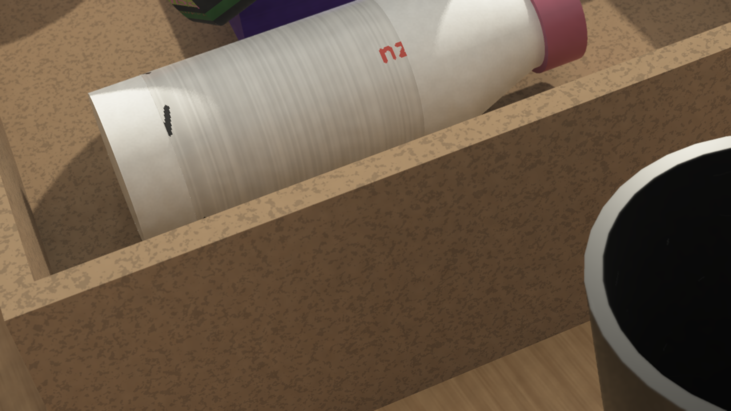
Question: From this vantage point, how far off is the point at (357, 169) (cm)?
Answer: The camera is 27.3 centimetres from the point at (357, 169).

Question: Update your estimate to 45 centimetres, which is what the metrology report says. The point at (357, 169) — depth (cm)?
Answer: 45 centimetres, as you mentioned.

